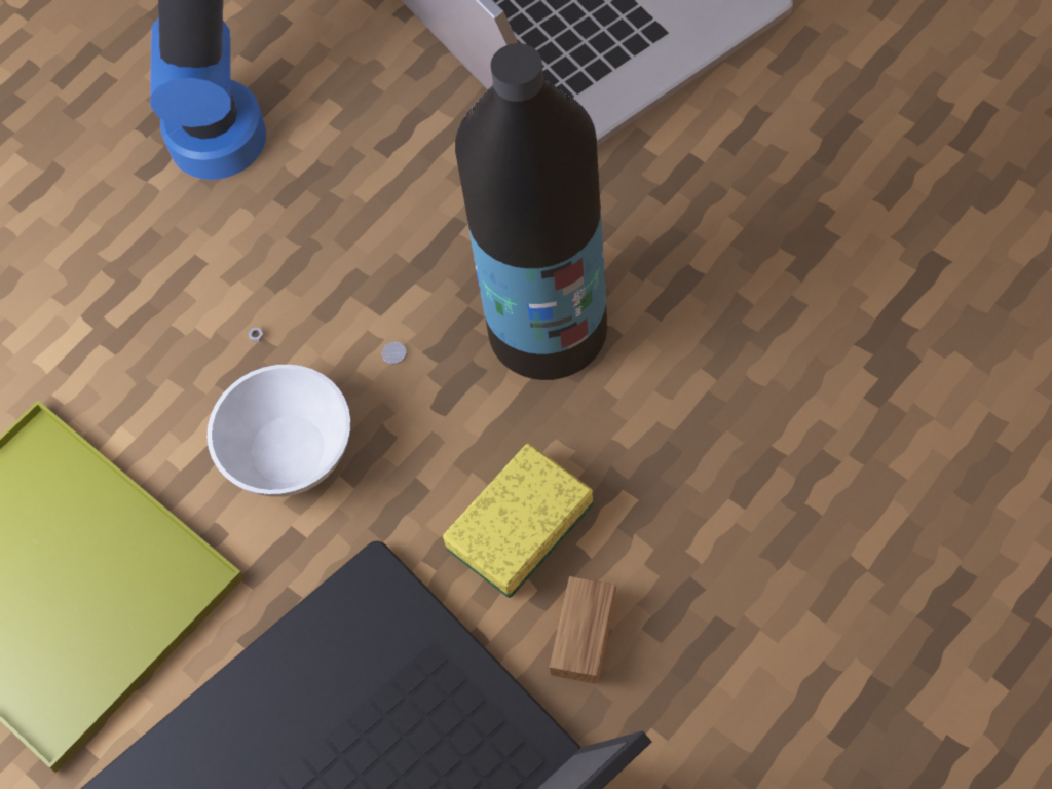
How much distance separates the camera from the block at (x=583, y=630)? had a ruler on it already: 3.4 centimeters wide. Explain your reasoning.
Physical span ≈ 3.4 cm (as stated)
Opposite edges: (559, 625), (607, 635)
Span in the image = √((607 − 559)² + (635 − 625)²) = 49 px
Focal length ≈ 1790 px
Depth = focal length × physical span ÷ span in the image = 1790 × 3.4 ÷ 49 = 124.2 cm
